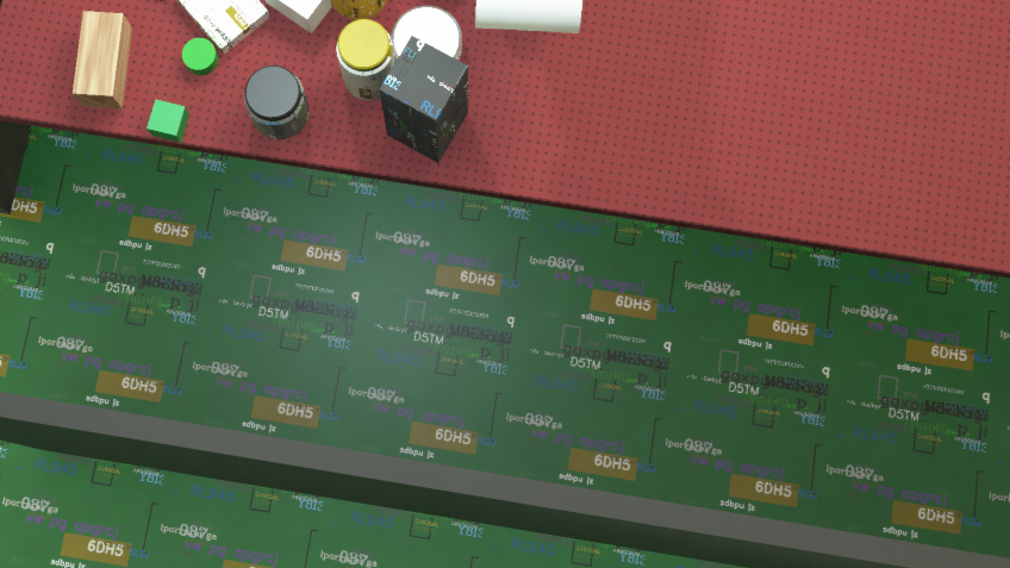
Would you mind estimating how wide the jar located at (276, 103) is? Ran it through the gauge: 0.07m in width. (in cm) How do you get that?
Actual size = 7.0 cm (as stated)
So the width is 7.0 cm.
